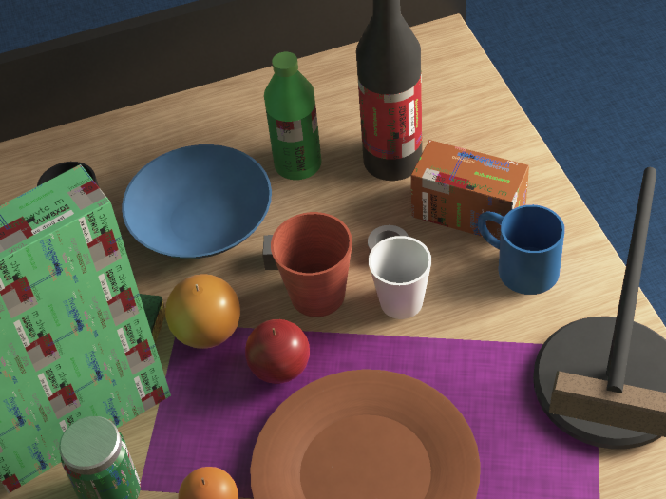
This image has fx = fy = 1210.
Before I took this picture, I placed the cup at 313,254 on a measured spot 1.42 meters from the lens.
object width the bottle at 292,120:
0.06 meters
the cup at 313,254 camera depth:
1.42 meters
